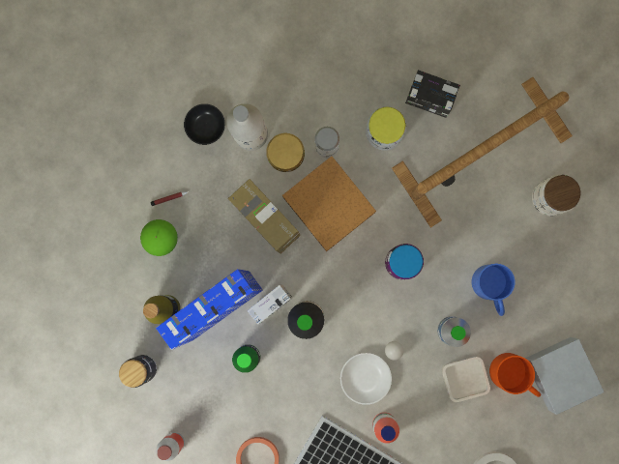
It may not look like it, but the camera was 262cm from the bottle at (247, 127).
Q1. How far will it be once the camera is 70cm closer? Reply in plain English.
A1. That comes to 192cm.

